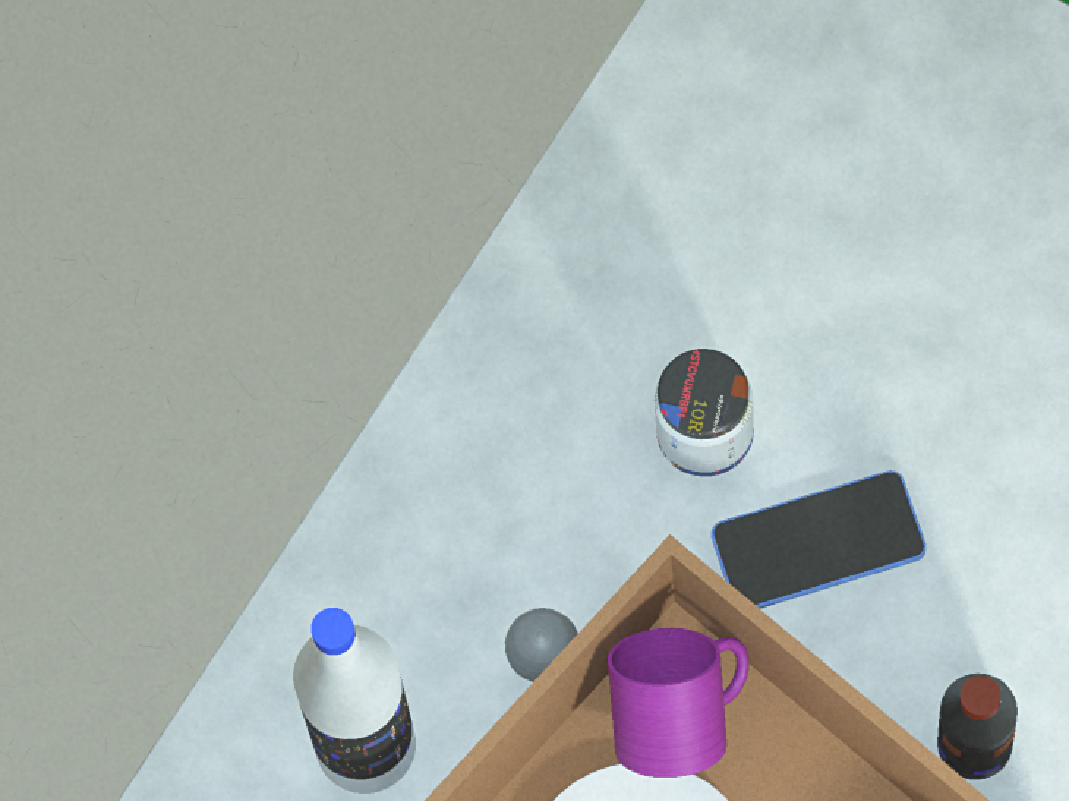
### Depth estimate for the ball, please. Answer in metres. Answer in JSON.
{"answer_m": 3.91}

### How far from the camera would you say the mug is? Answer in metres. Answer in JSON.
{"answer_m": 3.83}

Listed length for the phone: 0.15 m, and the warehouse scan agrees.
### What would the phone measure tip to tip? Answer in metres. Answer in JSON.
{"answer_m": 0.15}

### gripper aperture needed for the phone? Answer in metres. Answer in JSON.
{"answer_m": 0.07}

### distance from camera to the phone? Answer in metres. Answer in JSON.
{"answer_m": 3.9}

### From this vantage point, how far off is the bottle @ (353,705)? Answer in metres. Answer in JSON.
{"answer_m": 3.66}

